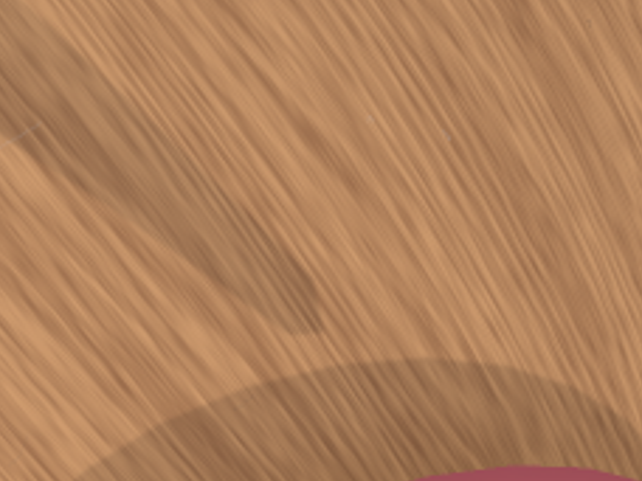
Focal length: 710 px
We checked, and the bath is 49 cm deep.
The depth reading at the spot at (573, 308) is 14.5 cm.
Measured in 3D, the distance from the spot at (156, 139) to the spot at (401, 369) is 6.5 cm.
